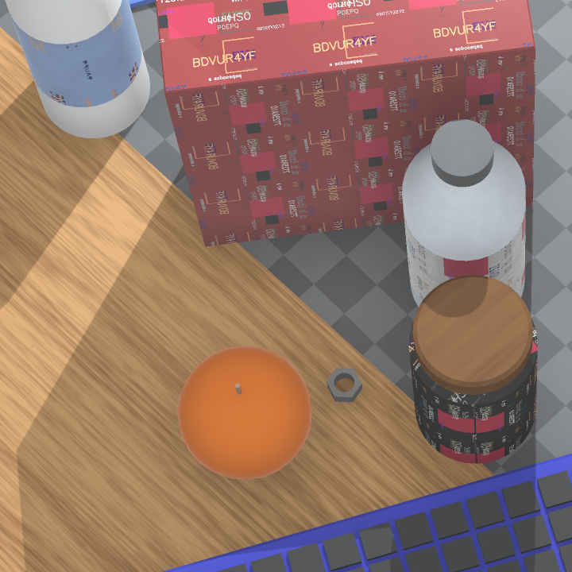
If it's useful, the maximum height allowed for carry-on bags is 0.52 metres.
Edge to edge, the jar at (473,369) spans 0.06 metres.
